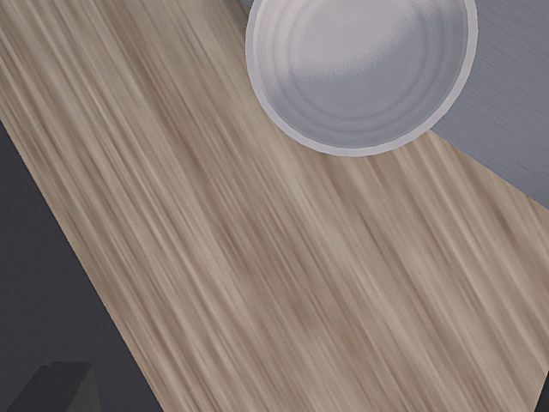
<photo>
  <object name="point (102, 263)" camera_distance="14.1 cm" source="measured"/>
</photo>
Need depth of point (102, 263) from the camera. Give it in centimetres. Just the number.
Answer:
14.1
